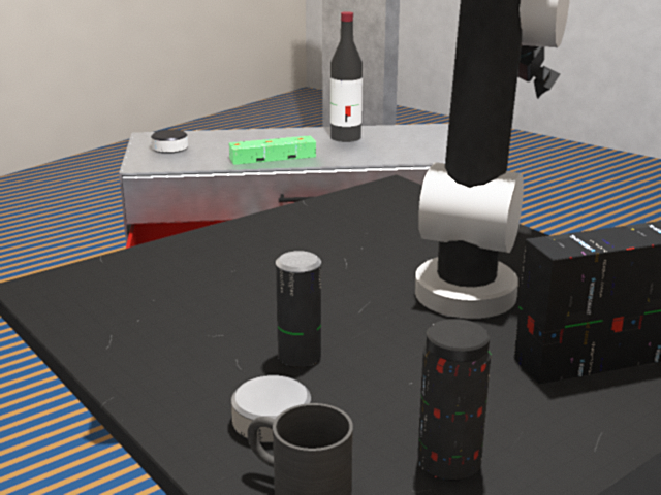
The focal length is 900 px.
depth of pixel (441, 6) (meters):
4.342
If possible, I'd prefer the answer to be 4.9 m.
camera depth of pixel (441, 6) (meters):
4.342
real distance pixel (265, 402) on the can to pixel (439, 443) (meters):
0.194
